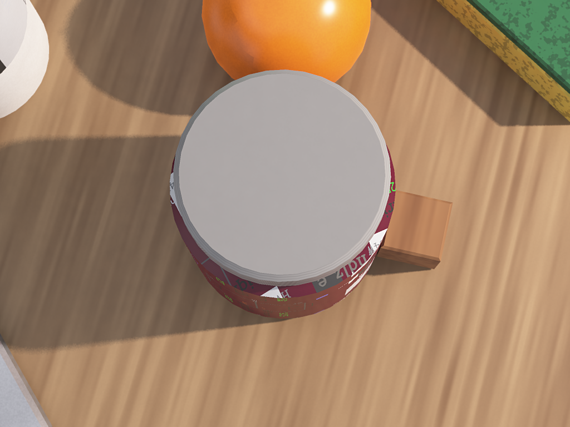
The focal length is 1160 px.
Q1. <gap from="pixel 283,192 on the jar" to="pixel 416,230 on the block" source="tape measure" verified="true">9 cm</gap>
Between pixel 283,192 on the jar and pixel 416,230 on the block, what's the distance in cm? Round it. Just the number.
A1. 9

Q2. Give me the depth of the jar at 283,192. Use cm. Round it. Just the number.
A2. 38

